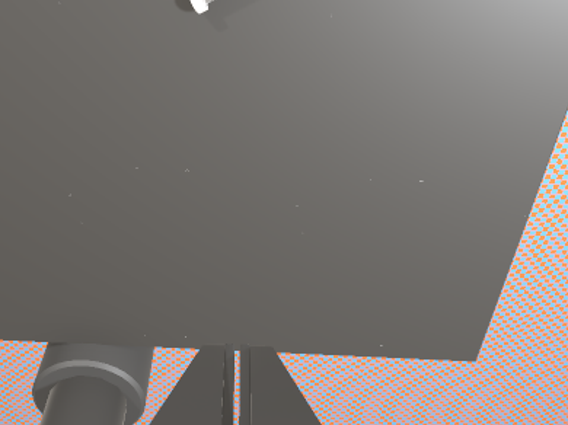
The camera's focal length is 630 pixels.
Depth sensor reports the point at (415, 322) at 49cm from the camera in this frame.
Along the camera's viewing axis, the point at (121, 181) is 40.3cm out.
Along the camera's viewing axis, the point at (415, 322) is 49cm out.
